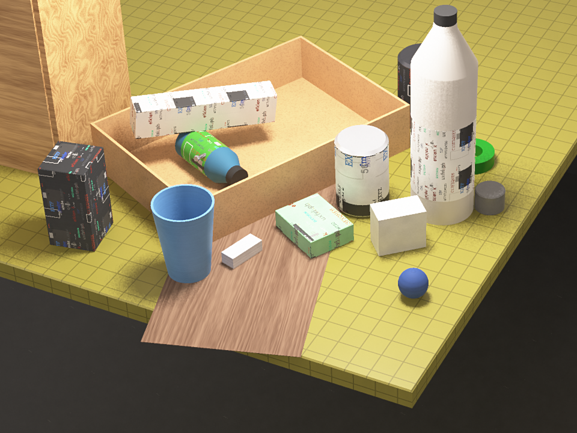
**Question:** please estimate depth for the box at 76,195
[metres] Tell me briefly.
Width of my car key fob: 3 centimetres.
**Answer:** Roughly 2.11 m from the viewpoint.

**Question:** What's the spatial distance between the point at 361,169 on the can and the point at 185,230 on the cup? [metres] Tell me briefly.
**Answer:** About 0.27 m.

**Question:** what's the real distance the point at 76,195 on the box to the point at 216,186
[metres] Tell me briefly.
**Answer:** roughly 0.24 m

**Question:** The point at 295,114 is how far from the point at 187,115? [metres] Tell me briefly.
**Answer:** I'd say 0.21 m.

